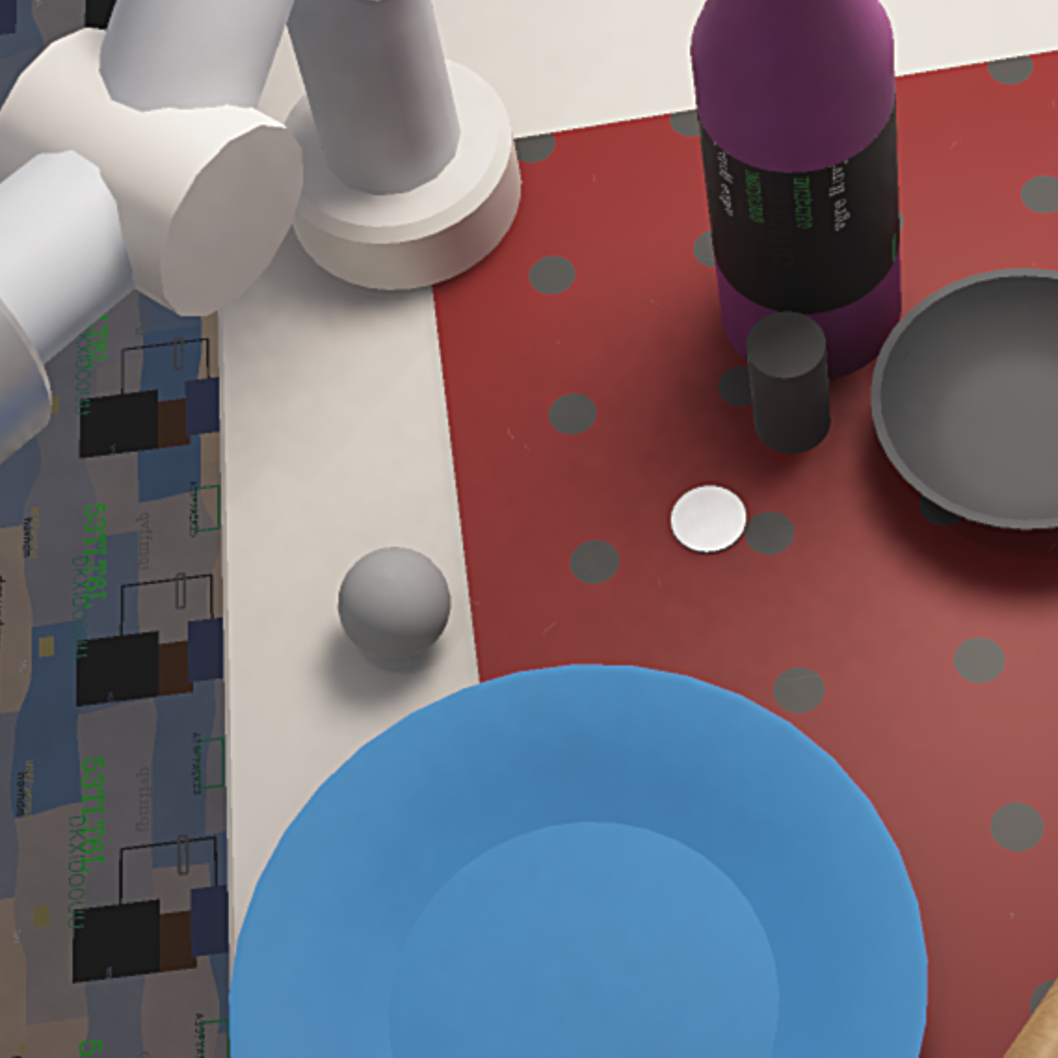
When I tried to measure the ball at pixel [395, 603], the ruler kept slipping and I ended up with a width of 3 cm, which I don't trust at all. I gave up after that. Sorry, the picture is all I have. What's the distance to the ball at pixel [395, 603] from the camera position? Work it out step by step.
Real span ≈ 3.3 cm
Edge pixels: (339, 603), (449, 603)
Span in the image = 449 - 339 = 110 px
Focal length ≈ 3010 px
Depth = focal length × real span / span in the image = 3010 × 3.3 / 110 = 90.3 cm
